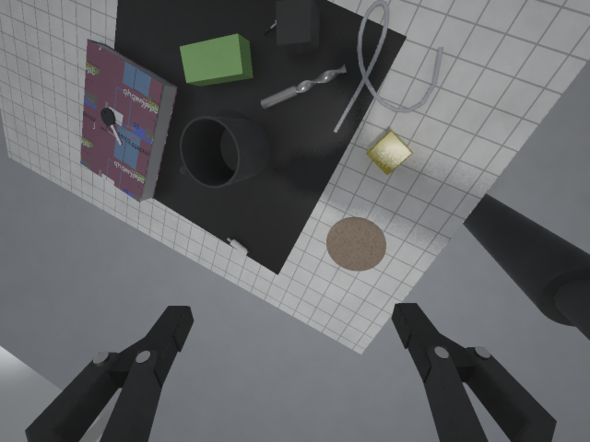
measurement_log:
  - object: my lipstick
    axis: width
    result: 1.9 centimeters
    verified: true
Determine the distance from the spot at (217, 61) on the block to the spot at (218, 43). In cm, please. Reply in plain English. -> They're about 2 centimetres apart.
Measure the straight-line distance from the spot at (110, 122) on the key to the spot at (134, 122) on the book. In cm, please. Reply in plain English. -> 4.9 centimetres or so.
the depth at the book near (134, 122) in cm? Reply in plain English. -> 40.6 centimetres, roughly.
